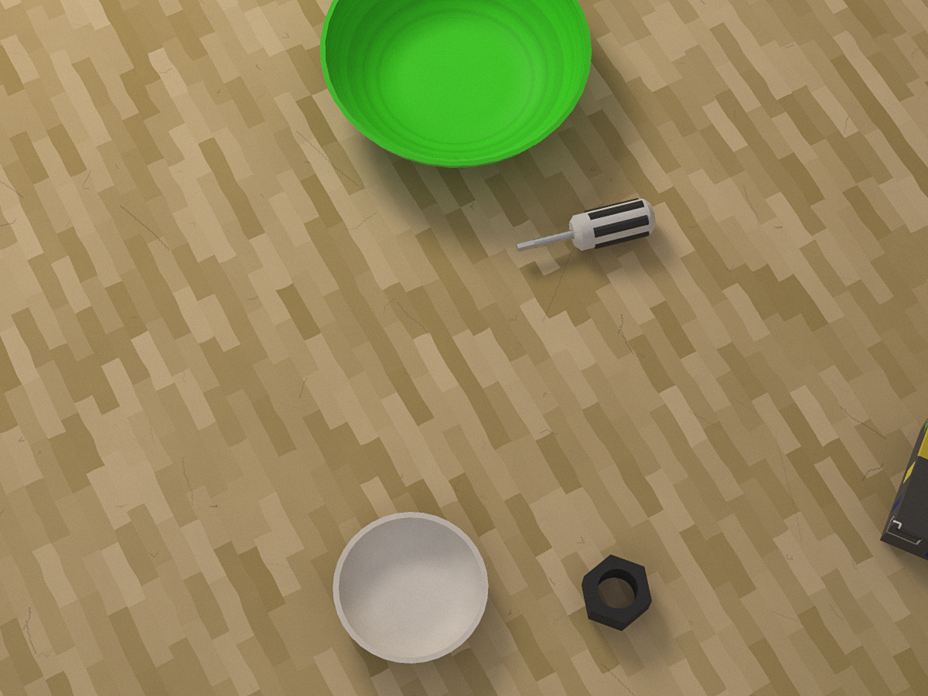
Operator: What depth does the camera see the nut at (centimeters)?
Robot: Around 89.4 cm.
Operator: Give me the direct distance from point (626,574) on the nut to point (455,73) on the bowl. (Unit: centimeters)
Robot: Around 32 cm.
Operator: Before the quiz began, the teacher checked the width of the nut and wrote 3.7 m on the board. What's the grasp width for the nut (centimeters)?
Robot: About 3.7 cm, going by the photo. Is 3.7 m a typo?
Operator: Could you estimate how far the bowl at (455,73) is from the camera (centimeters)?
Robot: Around 102 cm.
